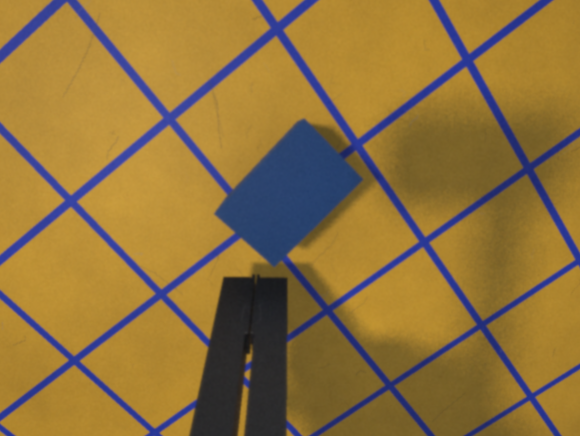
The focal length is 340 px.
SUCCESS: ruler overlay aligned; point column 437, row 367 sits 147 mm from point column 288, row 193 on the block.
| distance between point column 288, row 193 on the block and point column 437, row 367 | 147 mm |
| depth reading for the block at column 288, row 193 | 133 mm |
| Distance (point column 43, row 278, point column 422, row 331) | 205 mm |
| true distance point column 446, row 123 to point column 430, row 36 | 40 mm |
